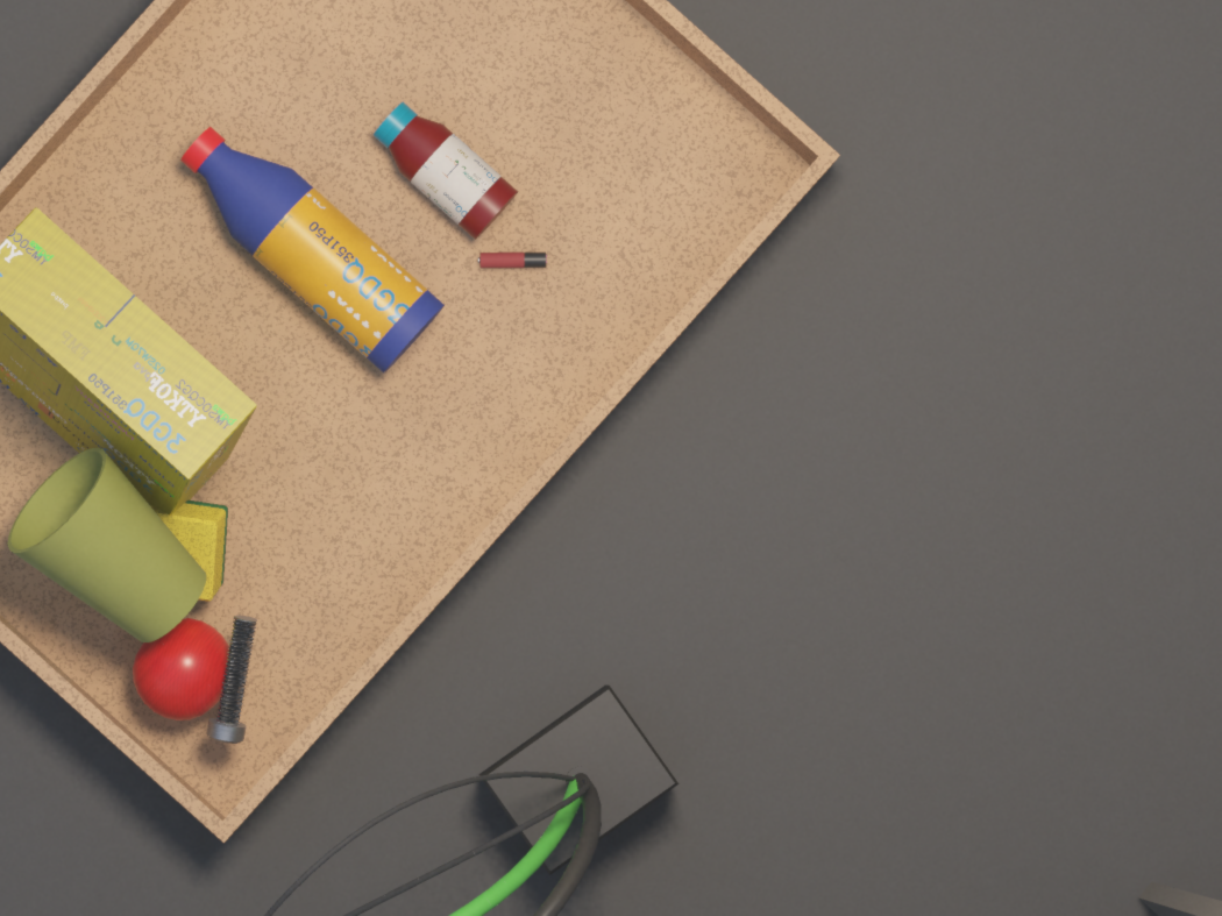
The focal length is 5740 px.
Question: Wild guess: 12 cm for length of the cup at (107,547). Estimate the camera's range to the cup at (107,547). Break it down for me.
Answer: Real span ≈ 13.0 cm
Opposite edges: (42, 483), (167, 632)
Span in pixels = √((167 - 42)² + (632 - 483)²) = 194 px
Depth = focal length · real span / span in pixels = 5740 · 13.0 / 194 = 384.6 cm
